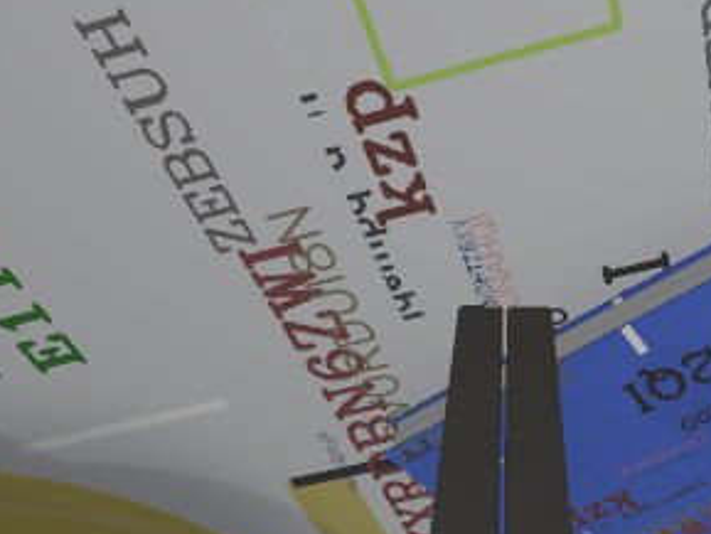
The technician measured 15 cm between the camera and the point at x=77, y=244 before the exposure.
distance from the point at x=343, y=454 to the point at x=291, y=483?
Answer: 2.1 cm
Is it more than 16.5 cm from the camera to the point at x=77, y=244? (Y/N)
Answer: N
